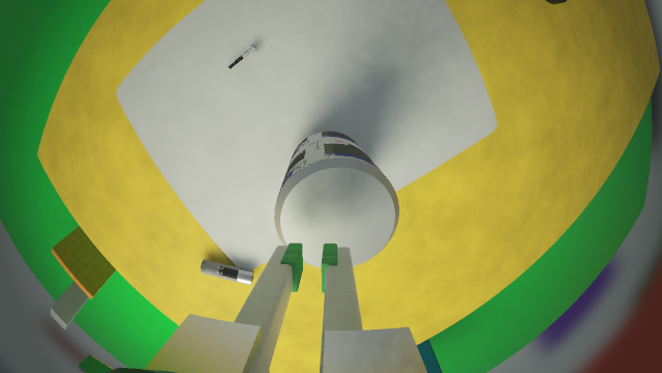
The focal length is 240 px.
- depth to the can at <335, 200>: 13.1 cm.
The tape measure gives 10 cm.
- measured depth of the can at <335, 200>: 10 cm.
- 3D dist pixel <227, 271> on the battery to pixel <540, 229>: 36.2 cm.
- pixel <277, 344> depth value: 25.9 cm.
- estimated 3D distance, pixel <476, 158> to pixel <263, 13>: 20.6 cm.
